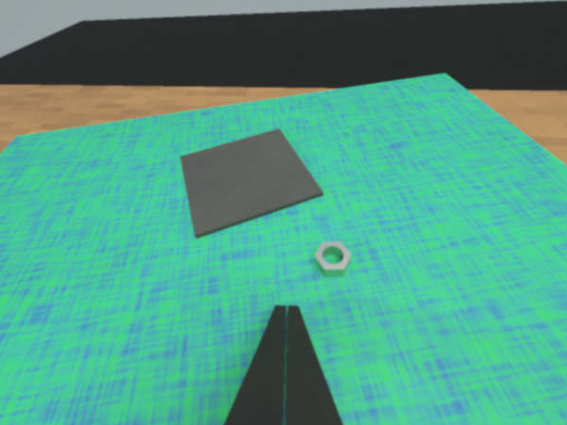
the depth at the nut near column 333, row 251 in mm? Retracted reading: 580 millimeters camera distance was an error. roughly 142 millimeters
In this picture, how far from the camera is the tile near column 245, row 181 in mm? roughly 185 millimeters
